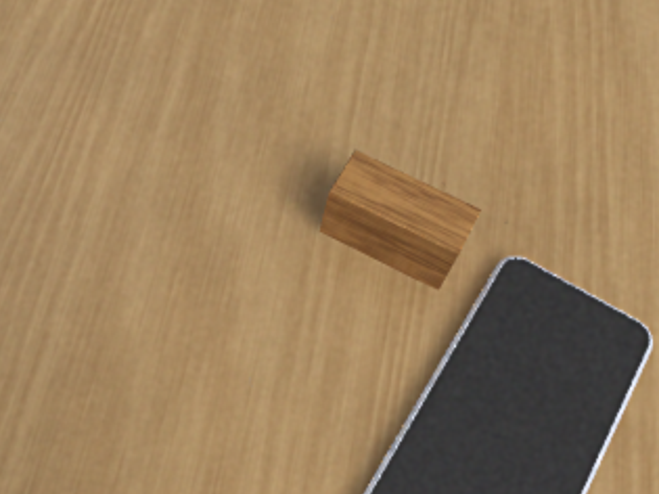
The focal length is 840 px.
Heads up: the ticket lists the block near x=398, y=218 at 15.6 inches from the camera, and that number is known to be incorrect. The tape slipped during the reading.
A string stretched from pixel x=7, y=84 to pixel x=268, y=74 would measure 5 inches.
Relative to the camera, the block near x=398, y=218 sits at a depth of 14 inches.
